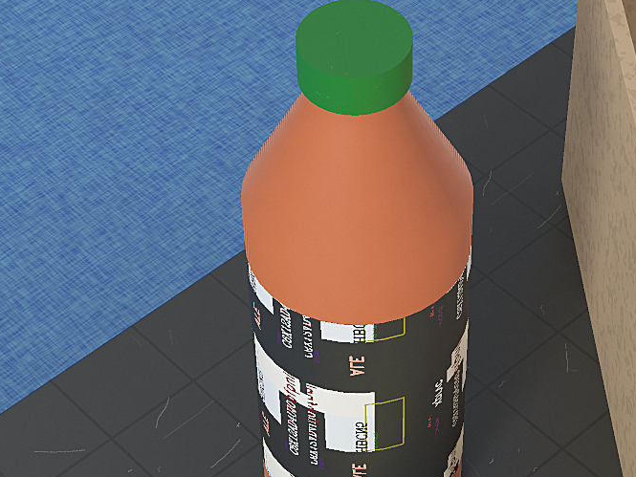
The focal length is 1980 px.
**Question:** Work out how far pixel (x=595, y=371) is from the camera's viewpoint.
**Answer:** about 66.8 centimeters

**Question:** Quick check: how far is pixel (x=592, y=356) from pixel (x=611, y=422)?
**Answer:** about 2.8 centimeters

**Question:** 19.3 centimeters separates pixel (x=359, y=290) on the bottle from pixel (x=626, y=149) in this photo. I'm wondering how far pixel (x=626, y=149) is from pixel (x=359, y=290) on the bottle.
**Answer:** 19.3 centimeters

